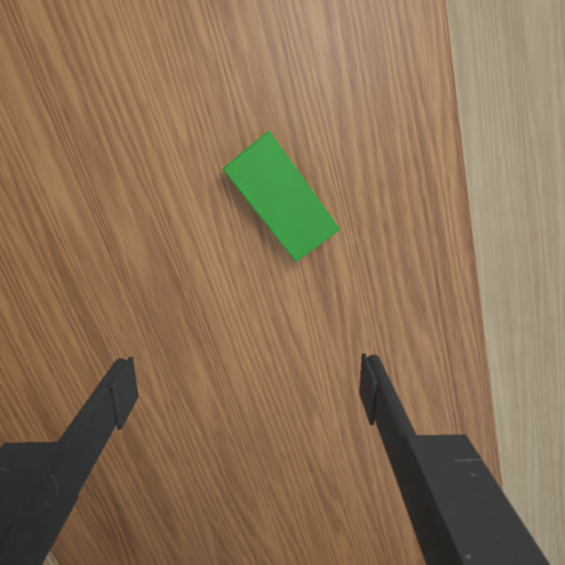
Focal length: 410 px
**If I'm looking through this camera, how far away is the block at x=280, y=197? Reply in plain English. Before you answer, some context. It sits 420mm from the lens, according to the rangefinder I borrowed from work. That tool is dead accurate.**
Relative to the camera, the block at x=280, y=197 sits at a depth of 420mm.

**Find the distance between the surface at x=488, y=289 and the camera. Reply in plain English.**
The surface at x=488, y=289 has a depth from the camera of 1631mm.

